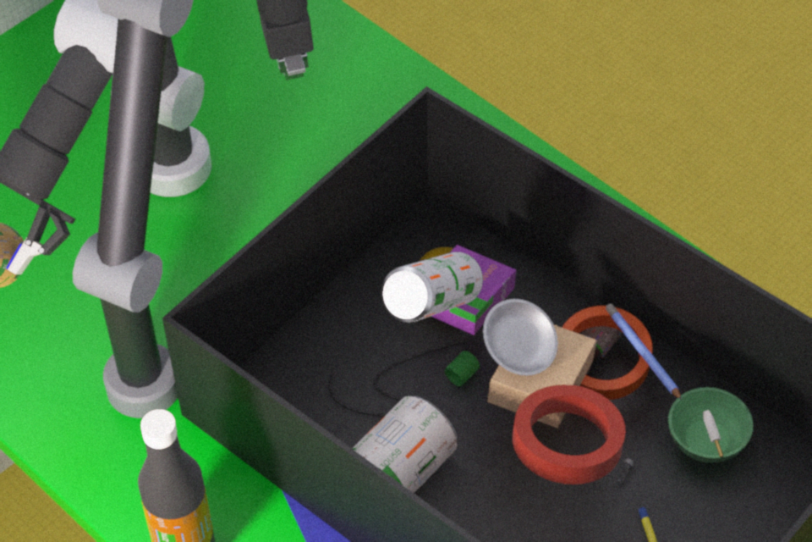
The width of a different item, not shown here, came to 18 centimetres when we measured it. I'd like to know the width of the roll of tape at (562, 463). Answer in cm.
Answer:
10 centimetres
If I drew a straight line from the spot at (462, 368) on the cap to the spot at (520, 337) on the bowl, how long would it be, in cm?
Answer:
10 centimetres
